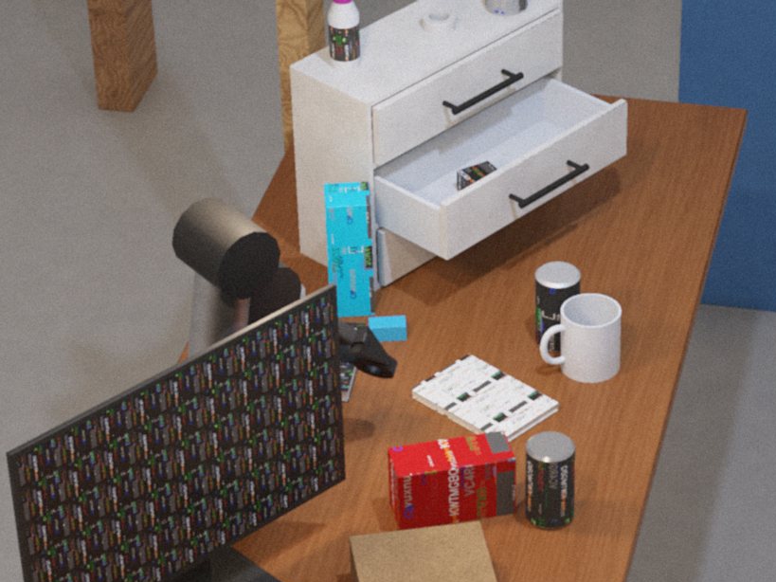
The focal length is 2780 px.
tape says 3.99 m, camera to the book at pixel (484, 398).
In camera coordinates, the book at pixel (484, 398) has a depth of 3.99 m.
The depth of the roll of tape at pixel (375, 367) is 3.88 m.
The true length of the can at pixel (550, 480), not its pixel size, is 0.13 m.
